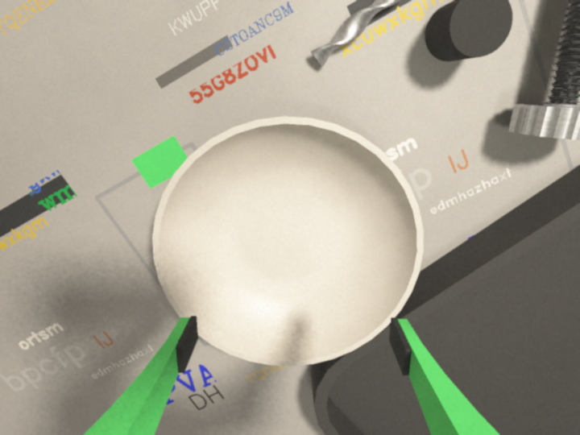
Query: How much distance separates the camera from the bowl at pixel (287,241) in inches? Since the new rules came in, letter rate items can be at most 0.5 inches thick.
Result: 8.4 inches.
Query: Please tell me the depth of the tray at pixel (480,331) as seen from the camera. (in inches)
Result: 9.2 inches.
